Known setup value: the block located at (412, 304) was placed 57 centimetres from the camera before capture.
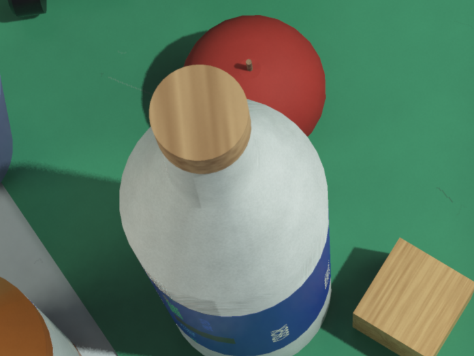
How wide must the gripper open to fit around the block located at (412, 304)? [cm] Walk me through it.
Distance from the camera = 57.0 cm (from the question)
Endpoints: (373, 280), (452, 328)
Size in the image = √((452 - 373)² + (328 - 280)²) = 92 px
Focal length ≈ 1810 px
True size = distance from the camera × size in the image / focal length = 57.0 × 92 / 1810 = 2.9 cm
